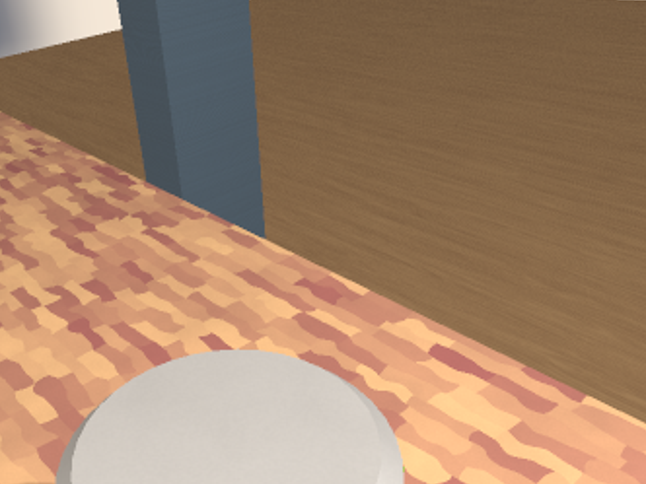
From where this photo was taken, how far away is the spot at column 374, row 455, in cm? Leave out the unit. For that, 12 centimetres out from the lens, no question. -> 12
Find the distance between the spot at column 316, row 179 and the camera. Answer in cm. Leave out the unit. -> 212
